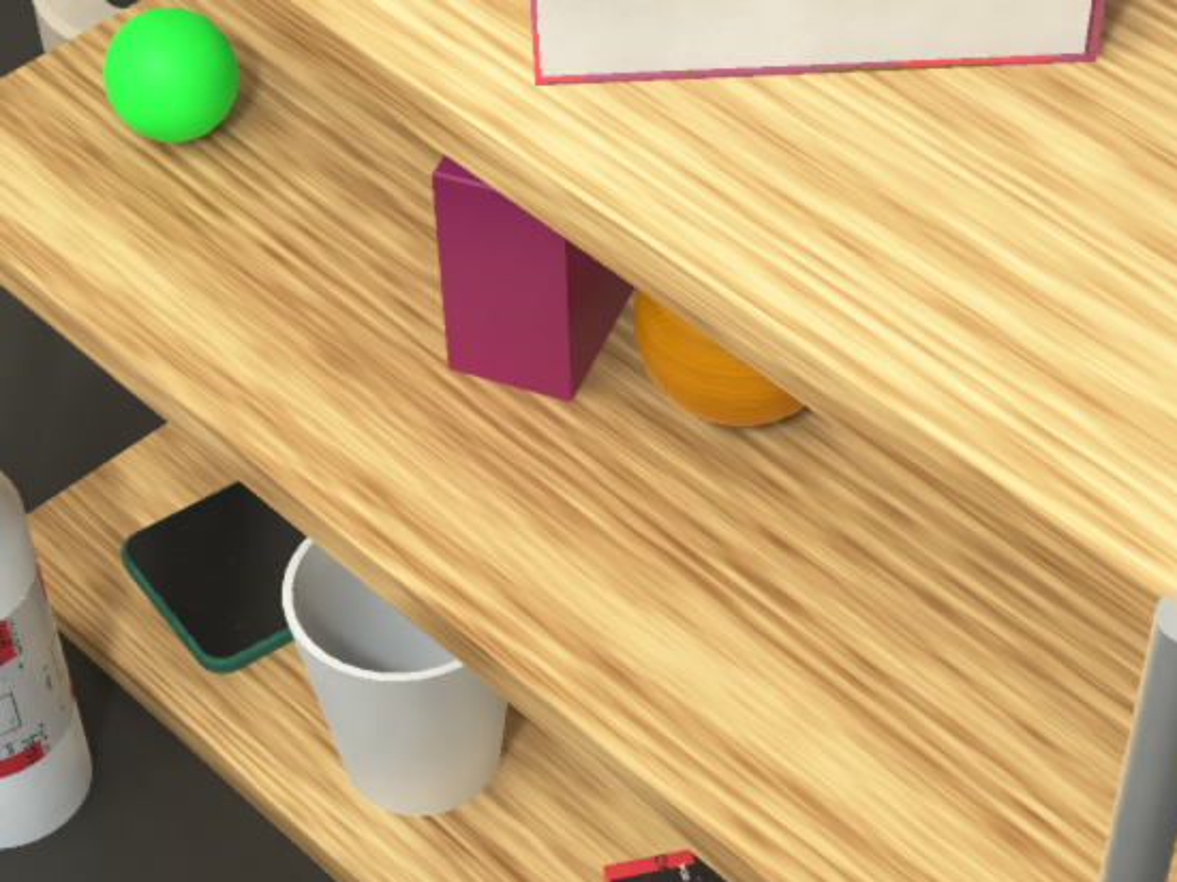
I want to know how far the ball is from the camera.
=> Depth: 854 millimeters.
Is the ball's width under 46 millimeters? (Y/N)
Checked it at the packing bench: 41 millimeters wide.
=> Y
